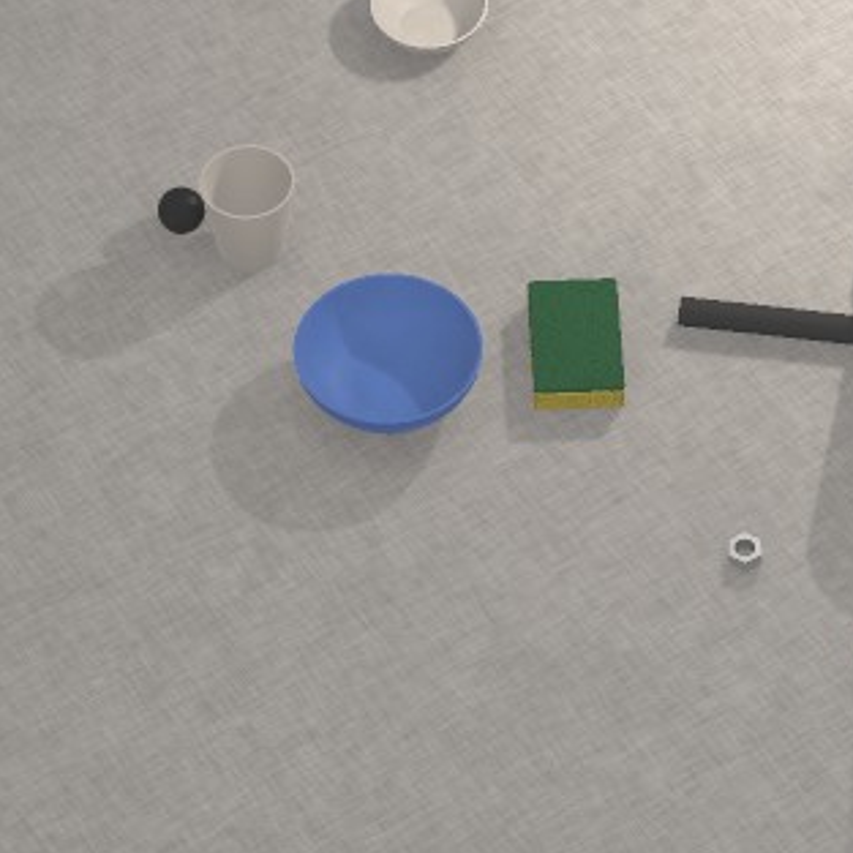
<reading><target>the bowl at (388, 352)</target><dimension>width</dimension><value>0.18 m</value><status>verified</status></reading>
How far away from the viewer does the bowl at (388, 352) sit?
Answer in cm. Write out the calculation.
Physical size = 18.0 cm (given)
Edges: (295, 352), (481, 352)
Size in the image = 481 − 295 = 186 px
Focal length ≈ 4780 px
Depth = focal length × physical size / size in the image = 4780 × 18.0 / 186 = 462.6 cm
